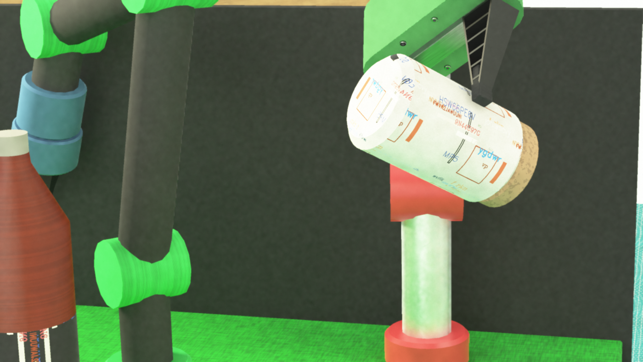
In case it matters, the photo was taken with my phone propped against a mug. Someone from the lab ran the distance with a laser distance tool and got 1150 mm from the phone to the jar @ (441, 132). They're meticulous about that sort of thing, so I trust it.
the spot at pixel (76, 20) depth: 1752 mm
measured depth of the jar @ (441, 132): 1150 mm
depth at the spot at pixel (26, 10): 1878 mm
